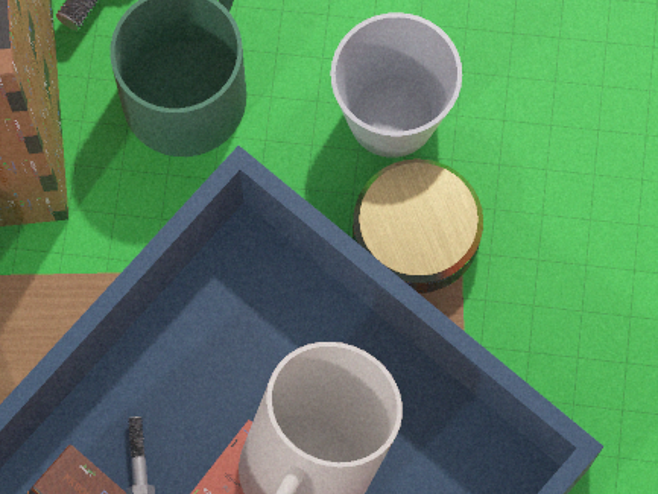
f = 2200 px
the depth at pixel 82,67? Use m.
1.52m

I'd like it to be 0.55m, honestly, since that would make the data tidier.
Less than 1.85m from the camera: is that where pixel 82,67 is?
yes

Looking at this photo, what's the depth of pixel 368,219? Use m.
1.45m

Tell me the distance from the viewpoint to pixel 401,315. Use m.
1.42m

